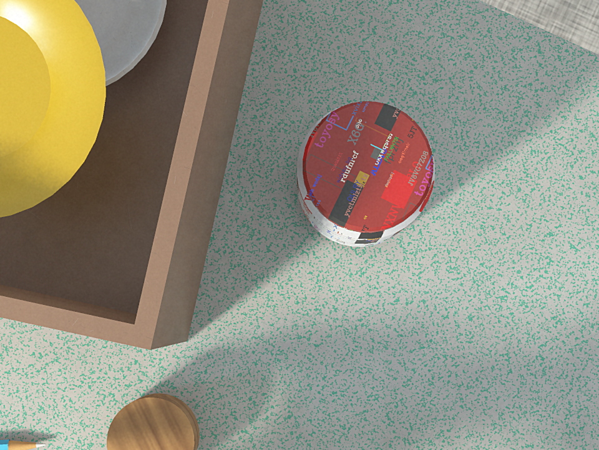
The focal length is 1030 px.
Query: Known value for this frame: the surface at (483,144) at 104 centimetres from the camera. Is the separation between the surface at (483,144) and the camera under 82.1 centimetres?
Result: no
